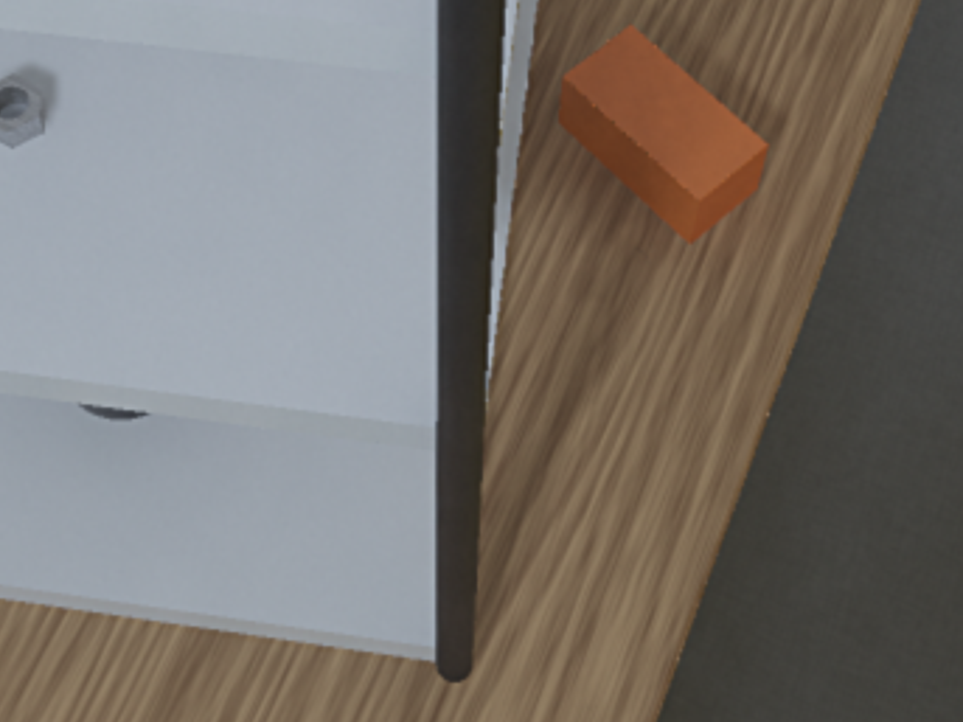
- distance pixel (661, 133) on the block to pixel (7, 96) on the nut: 0.316 m.
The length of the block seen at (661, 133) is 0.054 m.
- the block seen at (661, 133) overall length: 0.054 m.
